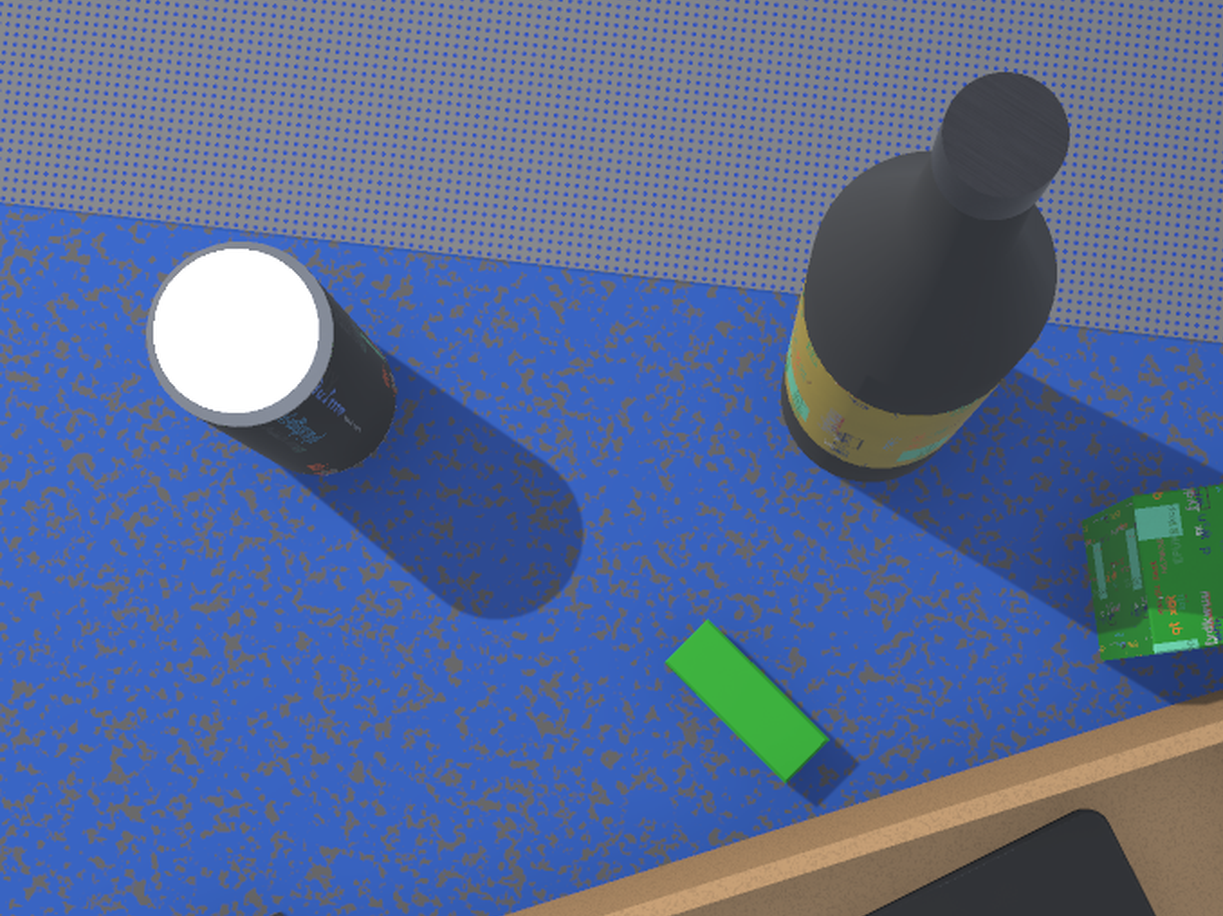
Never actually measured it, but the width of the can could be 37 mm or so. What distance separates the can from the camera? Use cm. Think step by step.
Physical size ≈ 6.2 cm
Opposite edges: (209, 424), (334, 299)
Apparent size = √((334 − 209)² + (424 − 299)²) = 177 px
Focal length ≈ 1570 px
Depth = focal length × physical size / apparent size = 1570 × 6.2 / 177 = 55.0 cm
